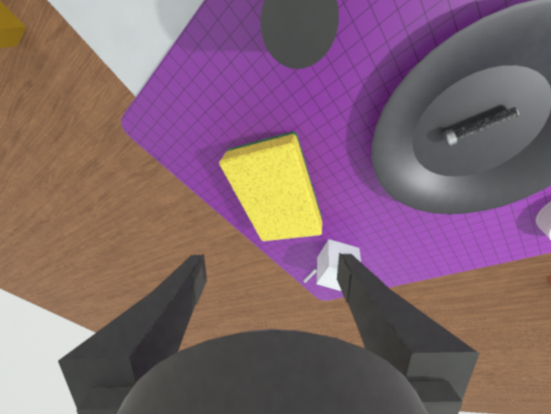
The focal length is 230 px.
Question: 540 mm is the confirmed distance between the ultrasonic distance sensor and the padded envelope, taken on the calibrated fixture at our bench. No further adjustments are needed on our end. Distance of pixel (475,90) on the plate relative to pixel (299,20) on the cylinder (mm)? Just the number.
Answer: 143

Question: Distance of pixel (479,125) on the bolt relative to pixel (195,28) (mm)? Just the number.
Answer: 225

